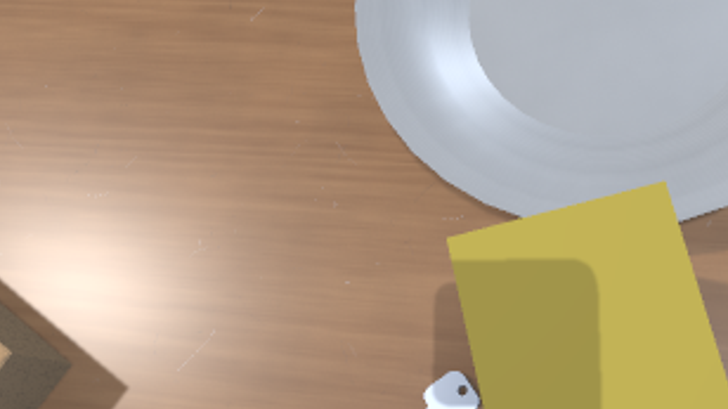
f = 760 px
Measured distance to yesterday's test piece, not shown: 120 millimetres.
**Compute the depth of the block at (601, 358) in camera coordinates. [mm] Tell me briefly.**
193 millimetres.

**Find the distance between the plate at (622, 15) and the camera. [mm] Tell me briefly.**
Roughly 323 millimetres from the viewpoint.

